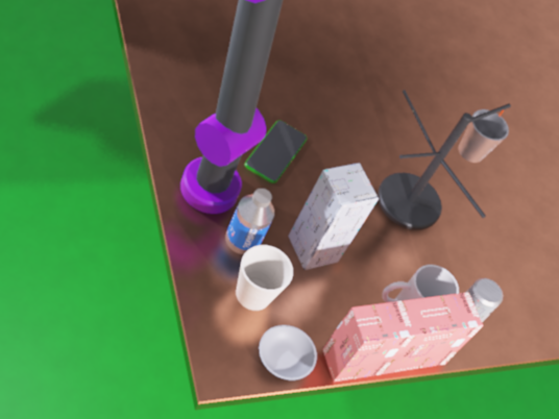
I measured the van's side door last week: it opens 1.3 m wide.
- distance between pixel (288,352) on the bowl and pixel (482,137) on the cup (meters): 0.5
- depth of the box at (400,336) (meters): 1.43
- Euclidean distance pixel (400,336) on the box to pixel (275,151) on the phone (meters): 0.48
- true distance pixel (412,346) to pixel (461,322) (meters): 0.09
